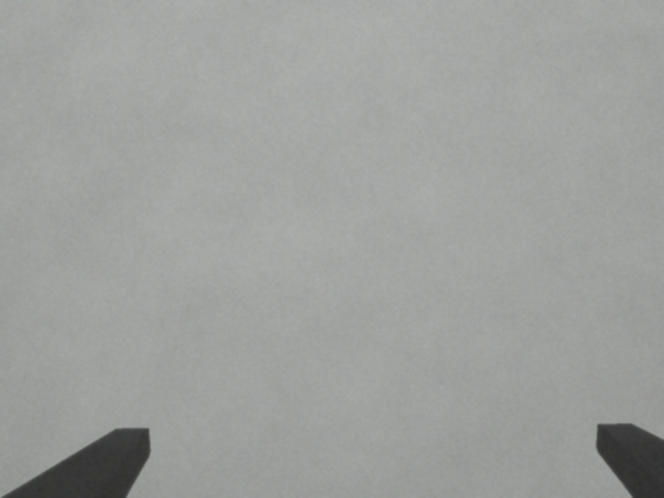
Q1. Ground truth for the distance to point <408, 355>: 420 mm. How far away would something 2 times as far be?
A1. 840 mm

